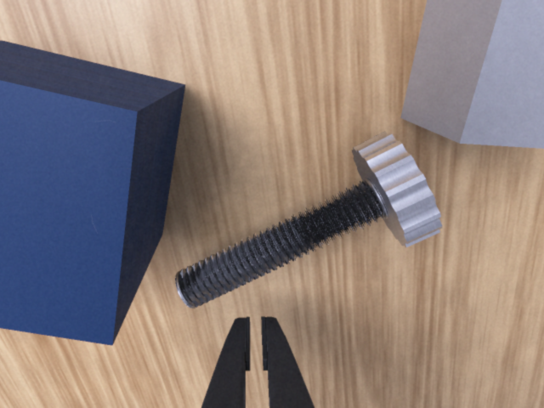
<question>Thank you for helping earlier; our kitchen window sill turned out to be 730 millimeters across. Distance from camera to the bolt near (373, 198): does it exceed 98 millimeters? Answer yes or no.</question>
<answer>yes</answer>
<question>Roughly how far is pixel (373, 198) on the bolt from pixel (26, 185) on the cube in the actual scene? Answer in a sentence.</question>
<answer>I get 97 millimeters.</answer>
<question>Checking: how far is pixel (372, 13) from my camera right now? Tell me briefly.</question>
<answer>About 120 millimeters.</answer>
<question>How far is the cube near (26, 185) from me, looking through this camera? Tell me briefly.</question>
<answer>Roughly 72 millimeters.</answer>
